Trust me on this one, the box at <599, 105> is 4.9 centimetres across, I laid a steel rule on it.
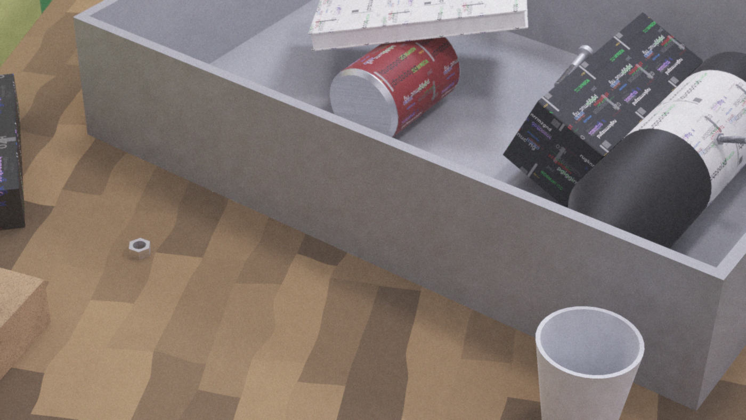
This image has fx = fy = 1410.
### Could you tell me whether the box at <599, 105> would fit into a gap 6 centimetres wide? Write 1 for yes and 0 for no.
1

